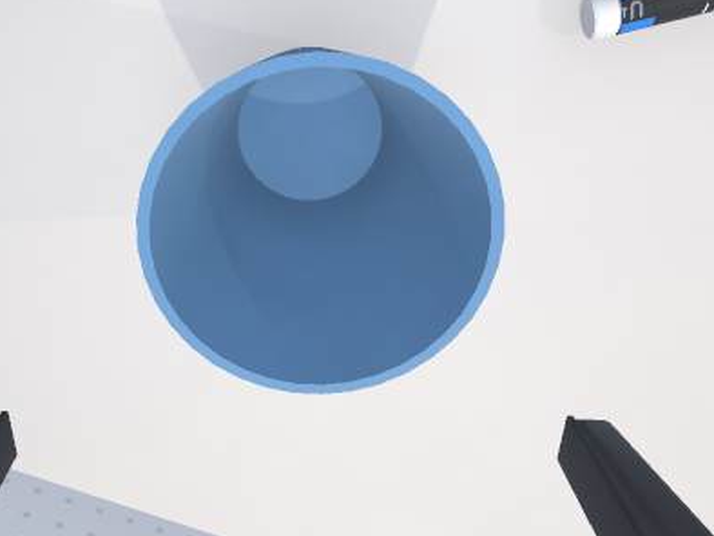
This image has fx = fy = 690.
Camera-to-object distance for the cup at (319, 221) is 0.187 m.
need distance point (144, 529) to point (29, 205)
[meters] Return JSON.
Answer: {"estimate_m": 0.211}
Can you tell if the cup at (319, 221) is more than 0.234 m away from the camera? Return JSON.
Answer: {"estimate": false}
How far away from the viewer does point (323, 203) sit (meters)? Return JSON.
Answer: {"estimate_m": 0.196}
